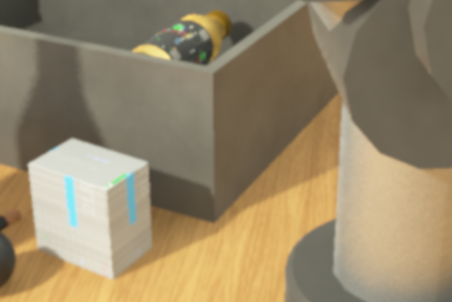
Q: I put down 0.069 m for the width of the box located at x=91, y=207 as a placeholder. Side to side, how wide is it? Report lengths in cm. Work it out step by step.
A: Distance from the camera ≈ 59.0 cm
Endpoints: (34, 211), (149, 205)
Size in the image = sqrt((149 - 34)^2 + (211 - 205)^2) = 115 px
Focal length ≈ 870 px
True size = distance from the camera * size in the image / focal length = 59.0 * 115 / 870 = 7.8 cm
